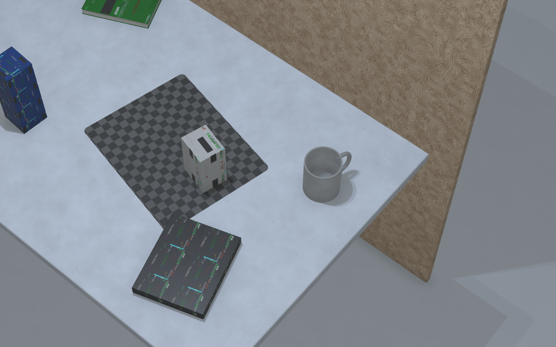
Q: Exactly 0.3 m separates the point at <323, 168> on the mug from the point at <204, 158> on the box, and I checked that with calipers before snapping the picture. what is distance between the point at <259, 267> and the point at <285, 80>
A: I get 0.5 m.
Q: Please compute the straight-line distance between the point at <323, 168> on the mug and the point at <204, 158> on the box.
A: According to the information above, 0.3 m.
